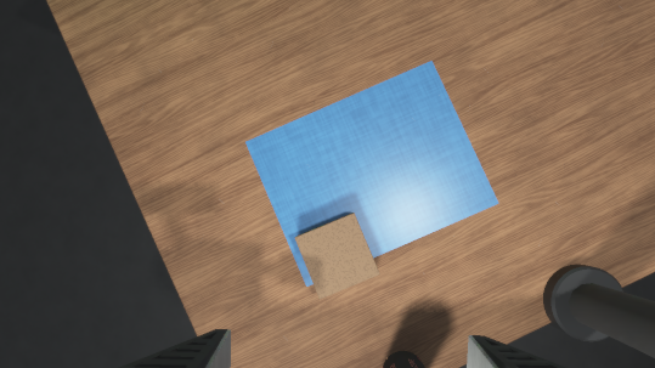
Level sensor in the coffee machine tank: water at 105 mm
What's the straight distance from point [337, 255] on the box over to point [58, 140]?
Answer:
1137 mm
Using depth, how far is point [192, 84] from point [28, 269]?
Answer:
1048 mm
